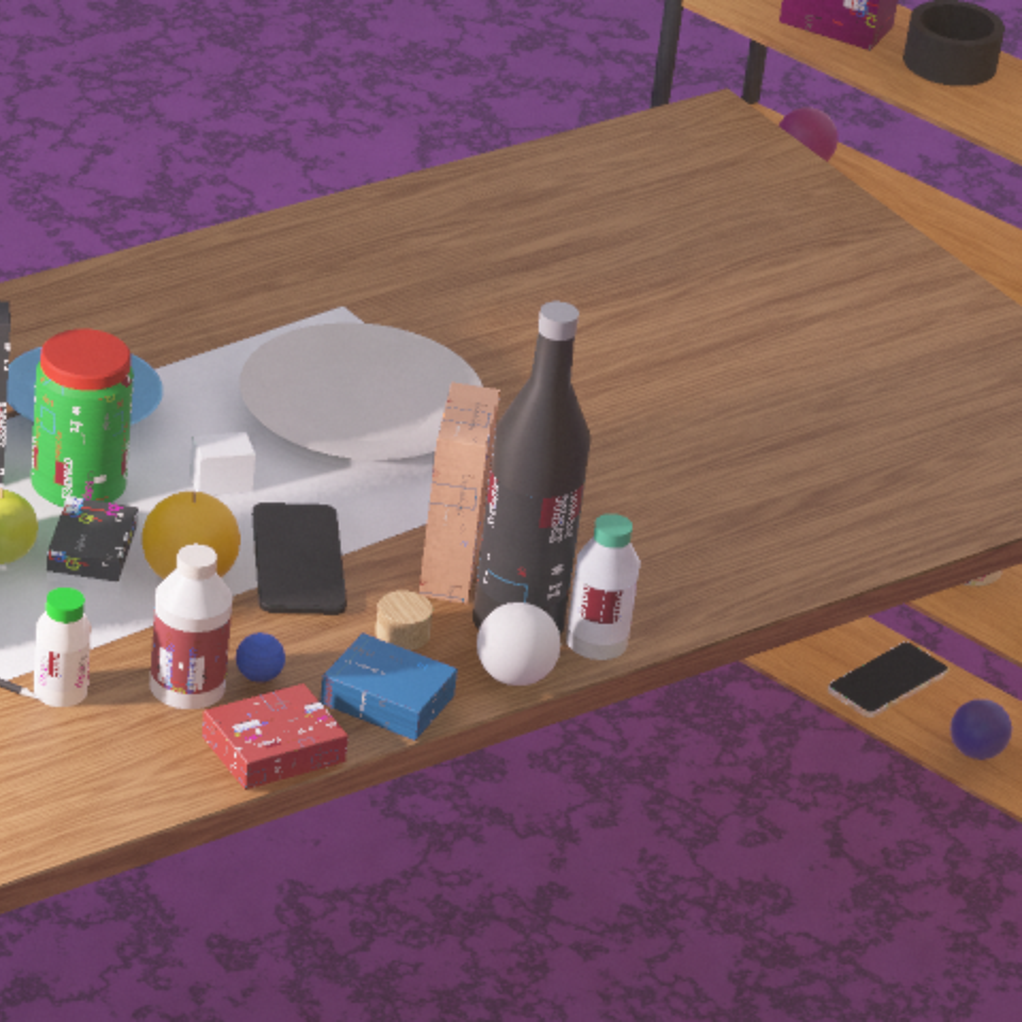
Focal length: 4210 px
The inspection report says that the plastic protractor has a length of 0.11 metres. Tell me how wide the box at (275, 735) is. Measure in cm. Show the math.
Distance ≈ 328.3 cm
Opposite edges: (216, 752), (335, 720)
Apparent size = √((335 − 216)² + (752 − 720)²) = 123 px
True size = distance × apparent size ÷ focal length = 328.3 × 123 ÷ 4210 = 9.6 cm
